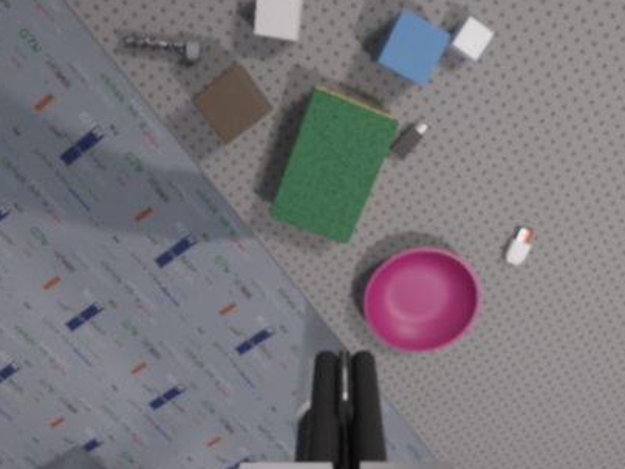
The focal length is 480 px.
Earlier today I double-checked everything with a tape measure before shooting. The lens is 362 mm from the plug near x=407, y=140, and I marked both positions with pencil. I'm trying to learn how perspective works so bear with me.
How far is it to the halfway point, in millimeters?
181 mm

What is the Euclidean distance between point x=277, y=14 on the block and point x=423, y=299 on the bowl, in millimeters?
246 mm

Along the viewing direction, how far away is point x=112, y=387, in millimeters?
1242 mm

